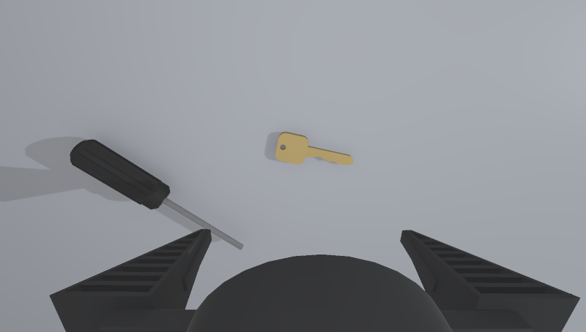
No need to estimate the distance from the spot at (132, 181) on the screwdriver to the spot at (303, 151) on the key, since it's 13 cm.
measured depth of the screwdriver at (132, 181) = 19.1 cm
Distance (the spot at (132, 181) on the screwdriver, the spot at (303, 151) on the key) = 13 cm
